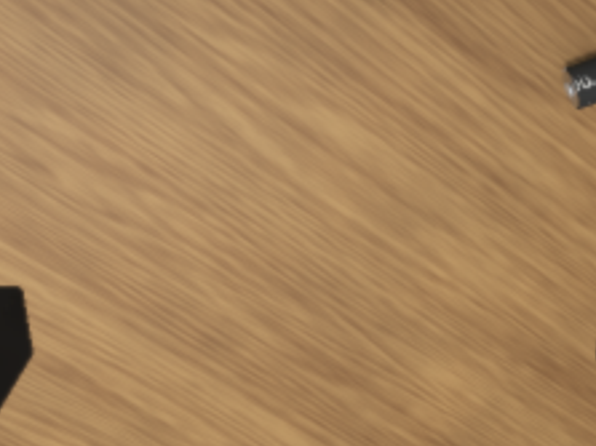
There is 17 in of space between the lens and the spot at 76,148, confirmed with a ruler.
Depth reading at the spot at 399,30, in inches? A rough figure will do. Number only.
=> 16
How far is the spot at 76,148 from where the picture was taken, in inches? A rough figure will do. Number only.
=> 17
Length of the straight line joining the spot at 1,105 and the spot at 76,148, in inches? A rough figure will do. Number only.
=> 2
